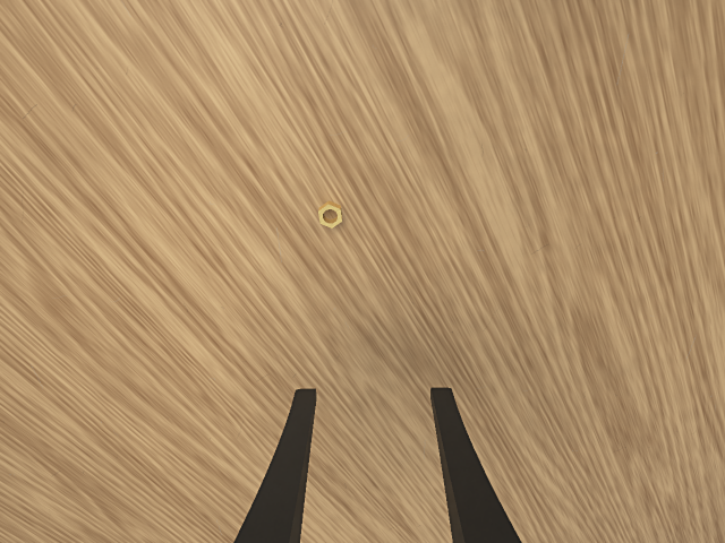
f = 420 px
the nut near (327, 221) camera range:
24.7 centimetres.
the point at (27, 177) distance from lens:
23.6 centimetres.
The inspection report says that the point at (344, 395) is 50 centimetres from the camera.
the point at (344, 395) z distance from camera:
50 centimetres.
